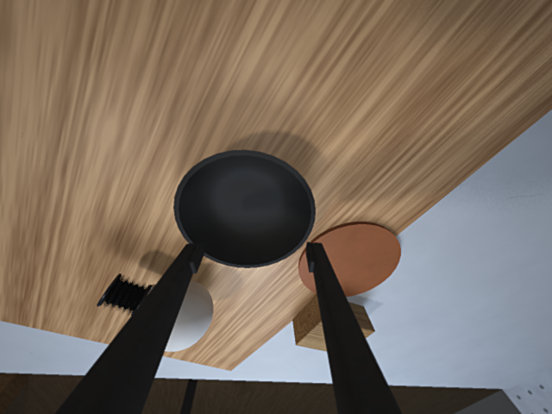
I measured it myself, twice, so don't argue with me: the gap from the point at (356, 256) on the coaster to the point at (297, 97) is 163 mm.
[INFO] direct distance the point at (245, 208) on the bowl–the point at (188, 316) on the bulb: 108 mm
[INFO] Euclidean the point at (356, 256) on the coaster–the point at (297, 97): 163 mm
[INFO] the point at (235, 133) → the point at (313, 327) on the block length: 219 mm
